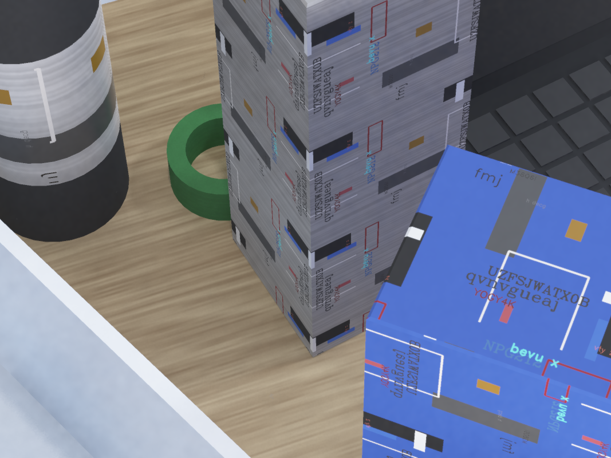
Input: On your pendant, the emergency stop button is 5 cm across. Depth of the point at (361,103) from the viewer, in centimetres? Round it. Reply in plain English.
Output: Approximately 58 cm.
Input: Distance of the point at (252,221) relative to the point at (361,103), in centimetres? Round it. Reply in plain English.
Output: Roughly 12 cm.
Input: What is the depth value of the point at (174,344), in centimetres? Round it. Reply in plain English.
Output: Close to 70 cm.
